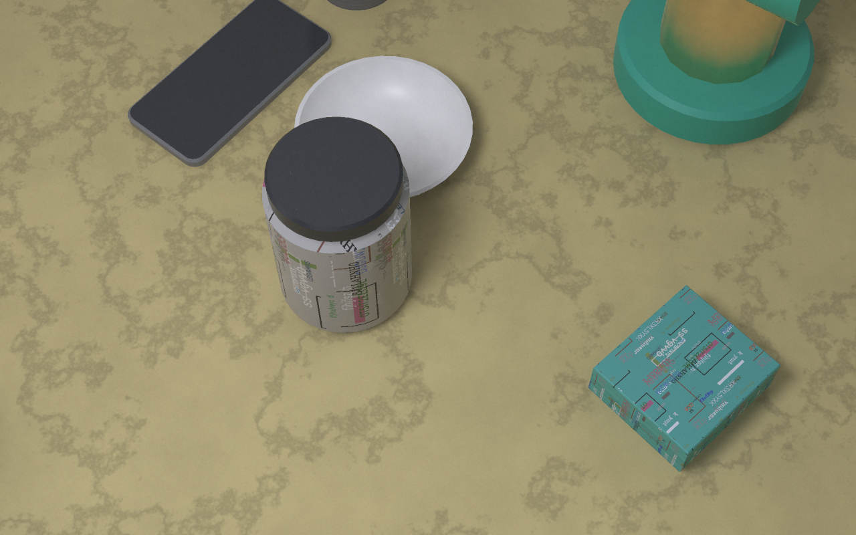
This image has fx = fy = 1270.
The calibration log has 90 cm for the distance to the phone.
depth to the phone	90 cm.
